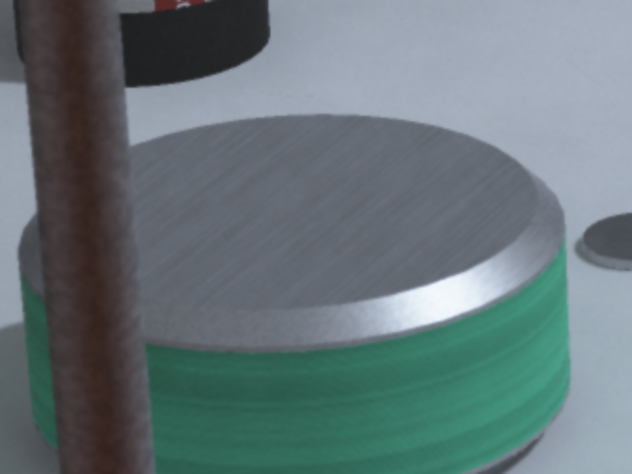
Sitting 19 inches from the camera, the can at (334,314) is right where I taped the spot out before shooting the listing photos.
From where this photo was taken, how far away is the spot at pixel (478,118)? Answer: ~23.8 inches.
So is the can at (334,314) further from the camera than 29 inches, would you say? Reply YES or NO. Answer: NO.
